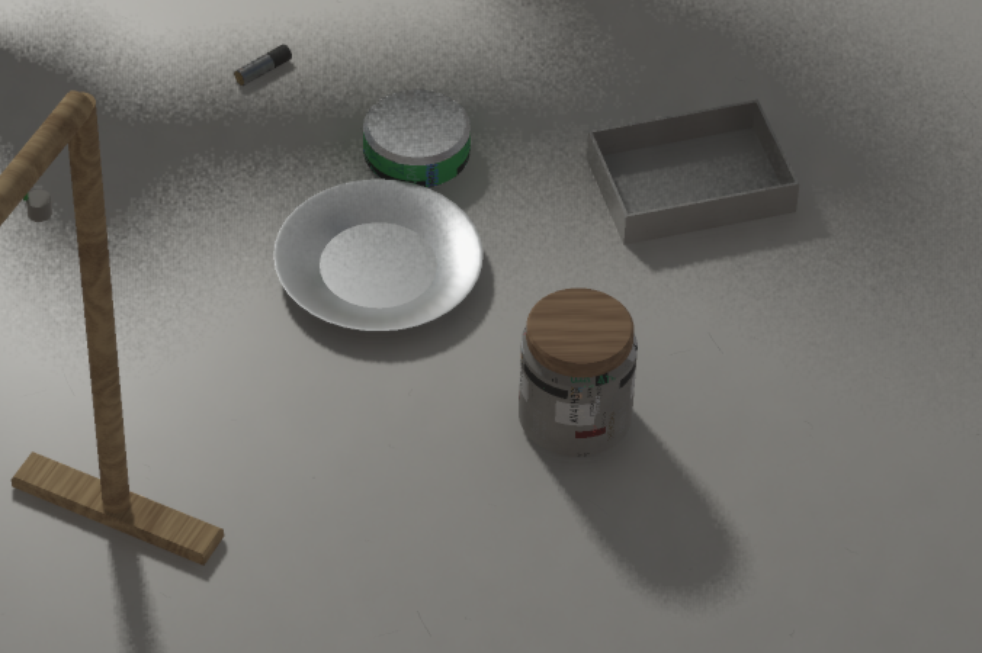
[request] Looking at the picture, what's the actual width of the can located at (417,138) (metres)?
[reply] 0.08m.
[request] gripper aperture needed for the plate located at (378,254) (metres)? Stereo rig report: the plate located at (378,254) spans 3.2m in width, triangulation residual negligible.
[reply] About 0.16m, going by the photo. Is 3.2m a typo?
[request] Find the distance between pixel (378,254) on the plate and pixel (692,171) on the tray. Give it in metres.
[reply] 0.26m.
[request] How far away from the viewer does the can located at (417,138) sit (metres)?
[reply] 2.63m.
